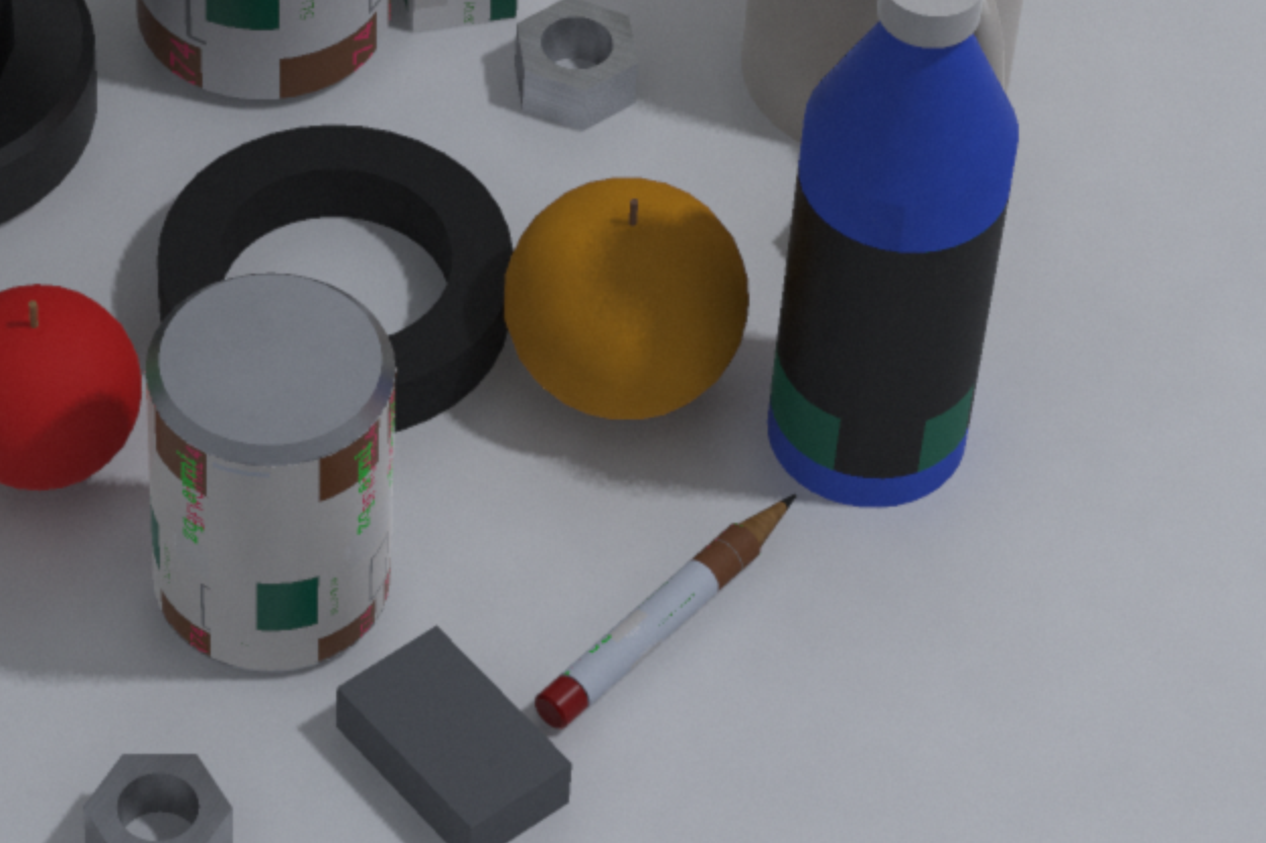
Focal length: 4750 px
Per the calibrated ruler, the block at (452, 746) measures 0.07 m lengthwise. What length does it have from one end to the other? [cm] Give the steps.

Real size = 7.0 cm (as stated)
So the length is 7.0 cm.
